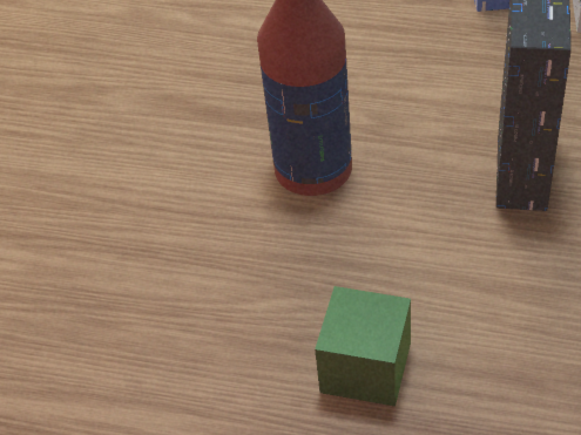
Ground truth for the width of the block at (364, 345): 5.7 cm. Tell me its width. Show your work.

Real size ≈ 5.7 cm (your figure)
So the width is 5.7 cm.
